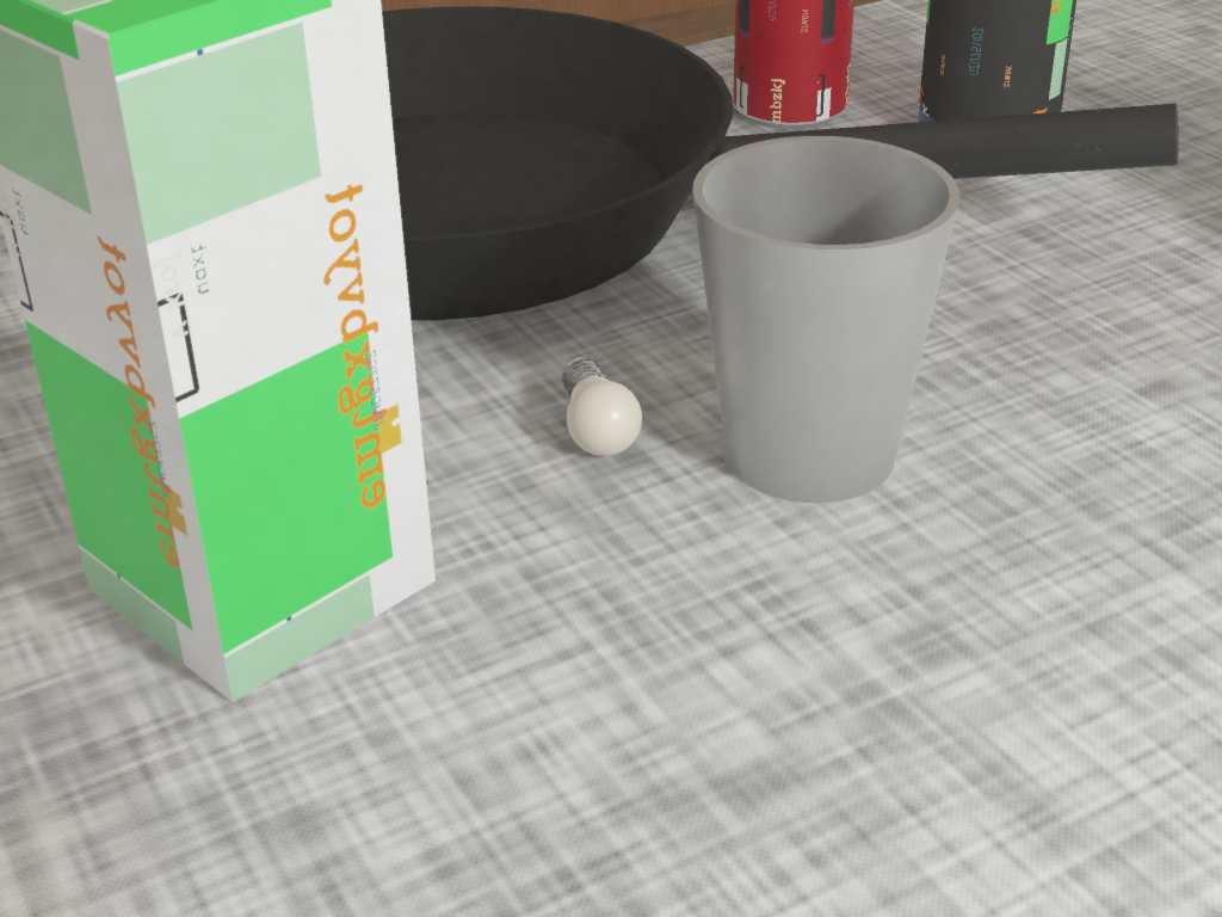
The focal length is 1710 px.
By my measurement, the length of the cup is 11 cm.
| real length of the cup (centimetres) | 11 |
